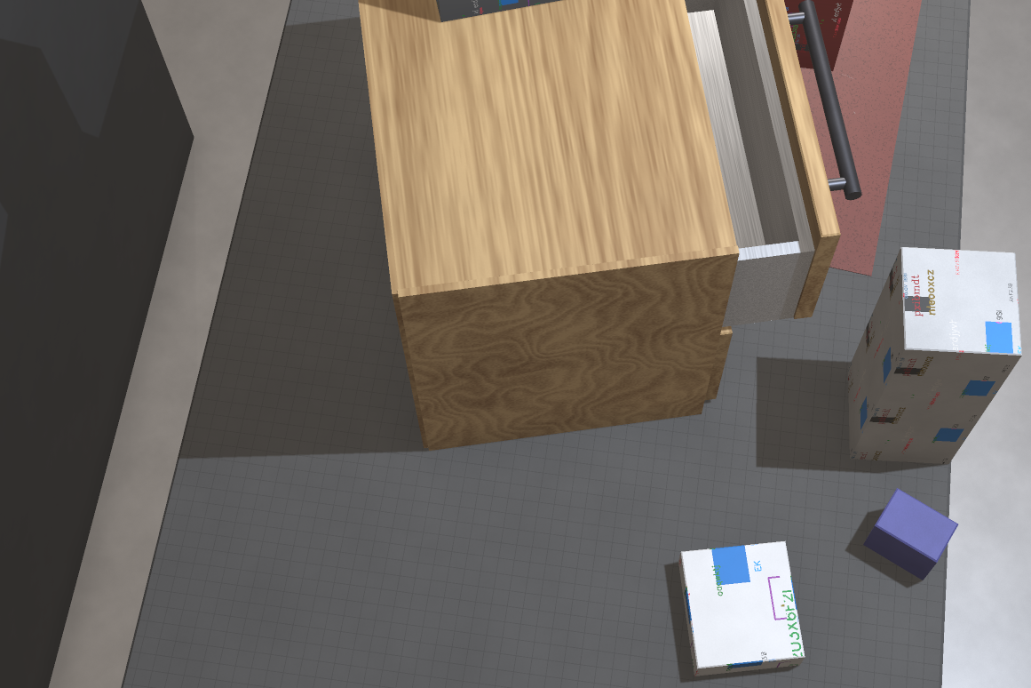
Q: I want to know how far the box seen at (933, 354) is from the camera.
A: About 99.8 cm.
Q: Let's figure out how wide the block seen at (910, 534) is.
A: About 4.7 cm.
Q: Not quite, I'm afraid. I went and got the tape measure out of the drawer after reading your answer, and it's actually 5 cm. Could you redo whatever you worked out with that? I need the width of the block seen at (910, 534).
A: 5 cm.
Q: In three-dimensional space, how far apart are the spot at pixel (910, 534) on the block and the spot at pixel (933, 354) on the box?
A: About 17.5 cm.
